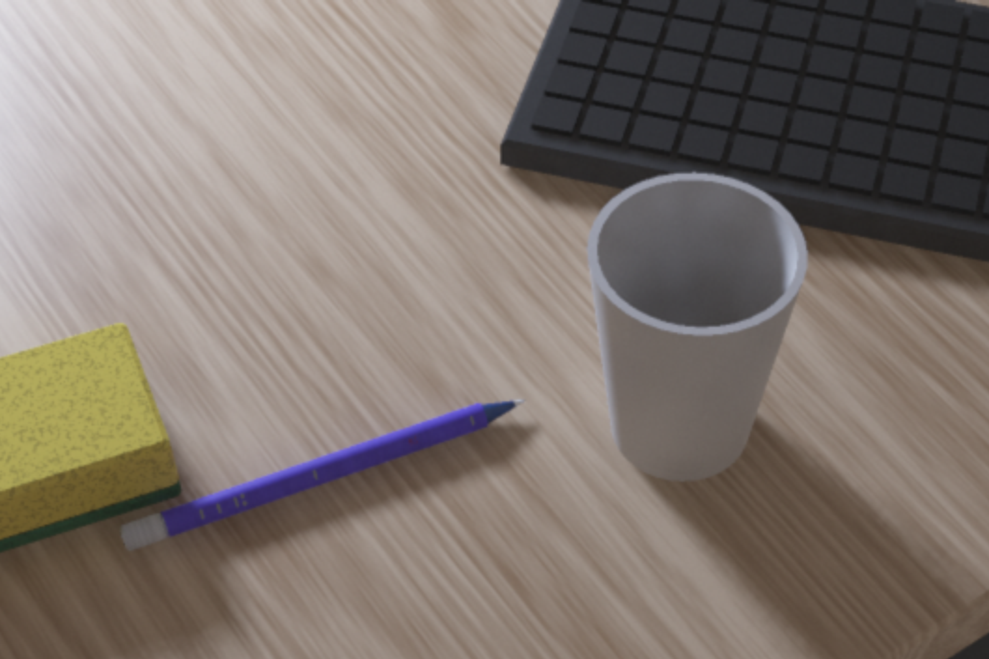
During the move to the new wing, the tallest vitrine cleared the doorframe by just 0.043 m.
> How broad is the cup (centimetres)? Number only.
6
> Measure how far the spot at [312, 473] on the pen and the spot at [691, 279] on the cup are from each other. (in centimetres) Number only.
14.1
